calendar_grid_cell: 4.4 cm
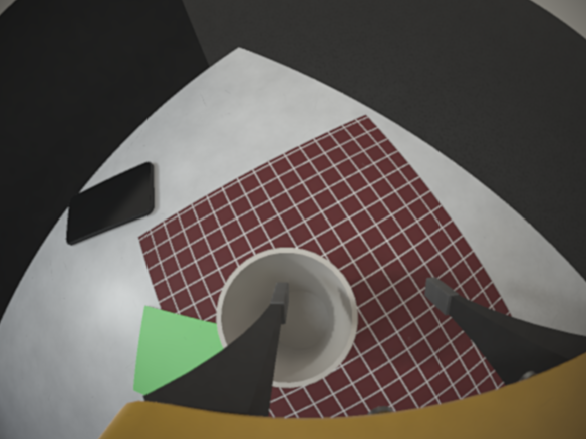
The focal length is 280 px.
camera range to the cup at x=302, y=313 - 23.6 cm.
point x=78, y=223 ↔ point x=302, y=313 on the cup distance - 31.4 cm.
